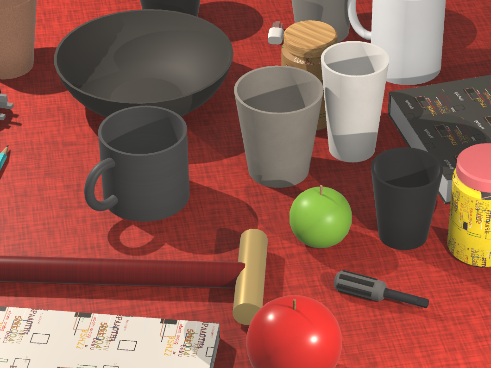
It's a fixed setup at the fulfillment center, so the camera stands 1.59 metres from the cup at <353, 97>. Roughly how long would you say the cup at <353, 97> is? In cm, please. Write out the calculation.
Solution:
Distance from the camera = 159.0 cm, as given
Endpoints: (355, 41), (355, 162)
Size in the image = 162 − 41 = 121 px
Focal length ≈ 1560 px
Real size = distance from the camera × size in the image ÷ focal length = 159.0 × 121 ÷ 1560 = 12.3 cm
